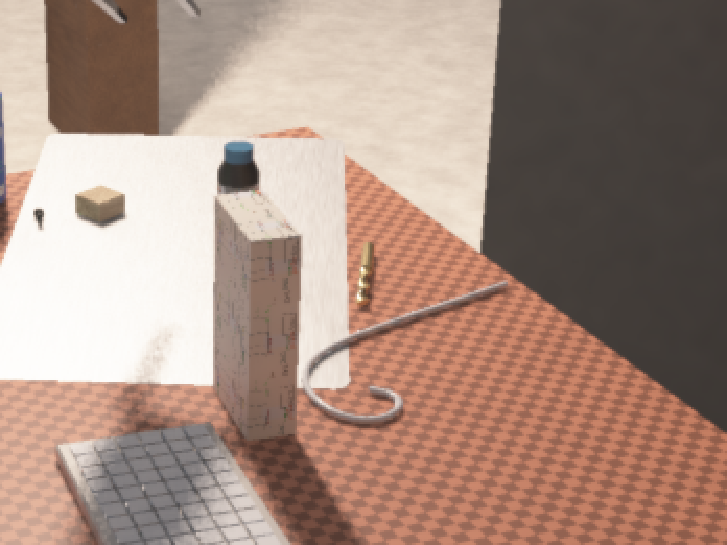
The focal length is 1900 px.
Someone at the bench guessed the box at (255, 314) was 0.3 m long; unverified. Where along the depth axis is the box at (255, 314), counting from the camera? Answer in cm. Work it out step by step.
Real size: about 20.0 cm
Edge pixels: (258, 191), (258, 439)
Size in pixels = 439 - 191 = 248 px
Depth = focal length * real size / size in pixels = 1900 * 20.0 / 248 = 153.2 cm
